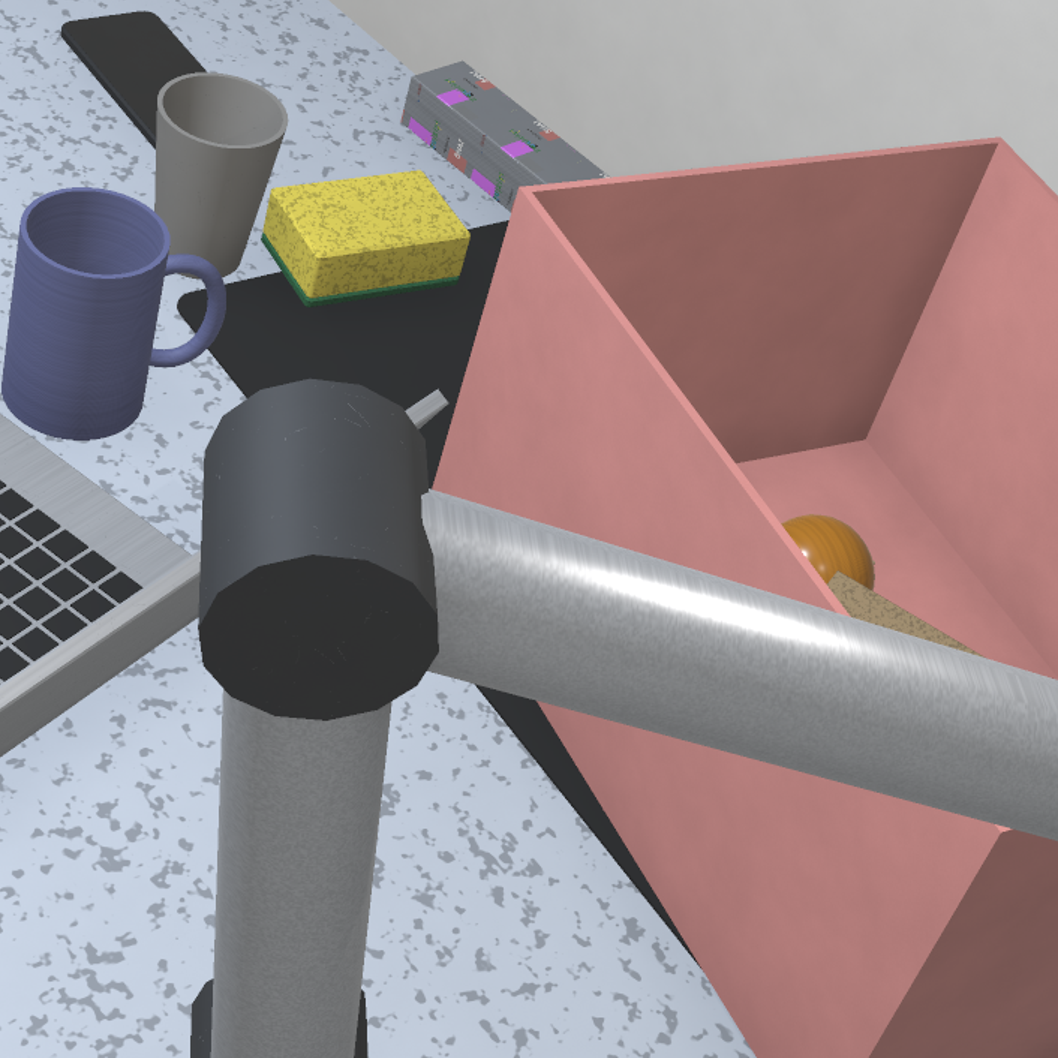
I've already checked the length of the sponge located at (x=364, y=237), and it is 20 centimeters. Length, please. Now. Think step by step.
Real span = 20.0 cm (given)
No estimate is needed, so the answer is 20.0 cm.
